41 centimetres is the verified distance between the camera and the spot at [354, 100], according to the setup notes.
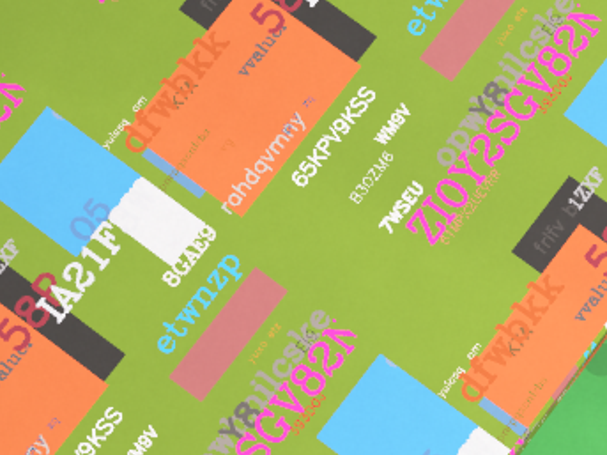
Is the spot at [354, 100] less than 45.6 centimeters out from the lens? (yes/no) Yes
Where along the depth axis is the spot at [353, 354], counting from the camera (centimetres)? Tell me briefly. Depth: 40.1 centimeters.
